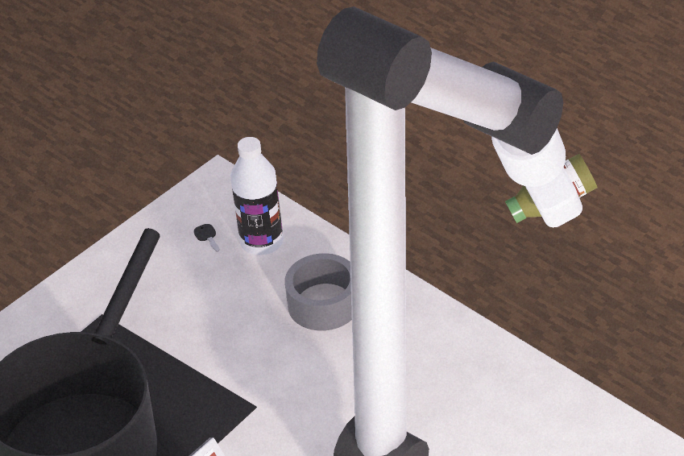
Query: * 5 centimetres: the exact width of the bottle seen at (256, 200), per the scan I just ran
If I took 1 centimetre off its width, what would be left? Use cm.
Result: 4 centimetres.
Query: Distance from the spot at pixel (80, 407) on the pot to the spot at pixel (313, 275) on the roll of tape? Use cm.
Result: 31 centimetres.
